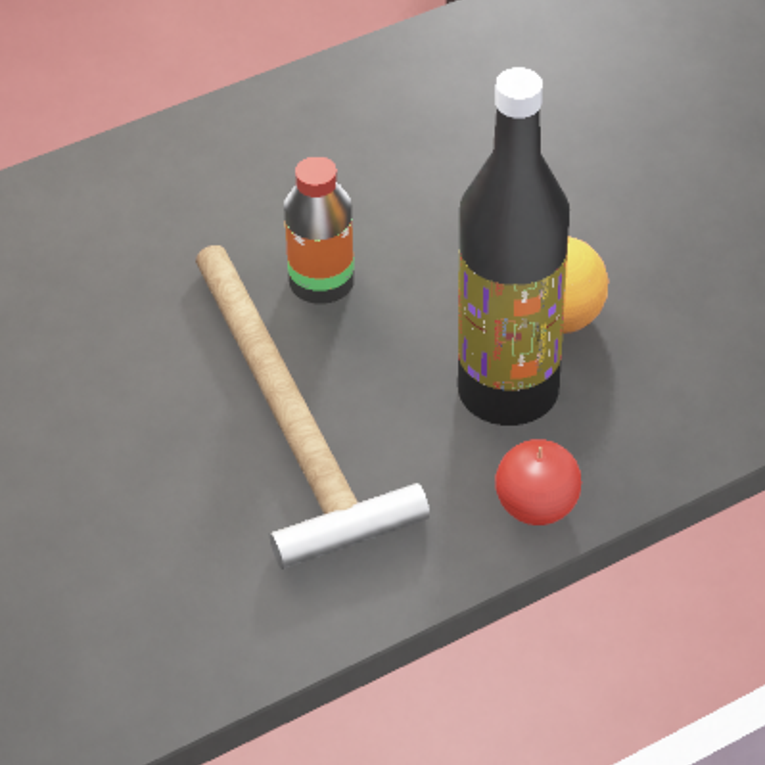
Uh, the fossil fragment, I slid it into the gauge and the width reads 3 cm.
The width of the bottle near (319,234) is 5 cm.
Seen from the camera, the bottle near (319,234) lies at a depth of 174 cm.
